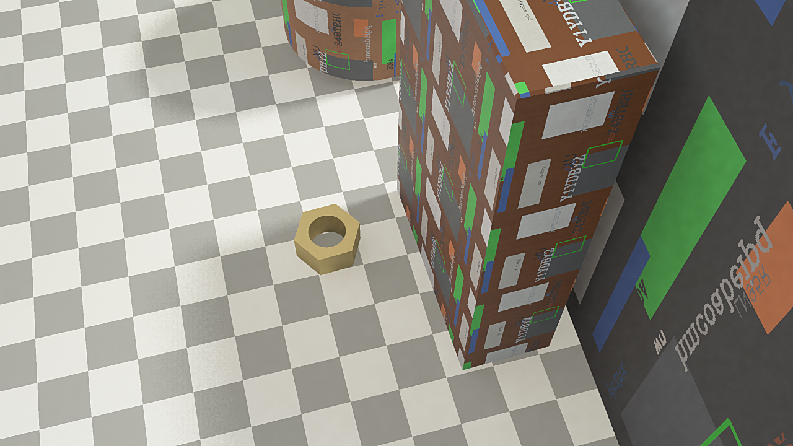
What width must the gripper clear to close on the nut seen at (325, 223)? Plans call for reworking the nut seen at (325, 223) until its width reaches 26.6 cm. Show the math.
Depth ≈ 36.4 cm
Opposite edges: (296, 247), (359, 231)
Span in the image = √((359 - 296)² + (247 - 231)²) = 65 px
Focal length ≈ 840 px
Actual span = depth · span in the image / focal length = 36.4 · 65 / 840 = 2.8 cm
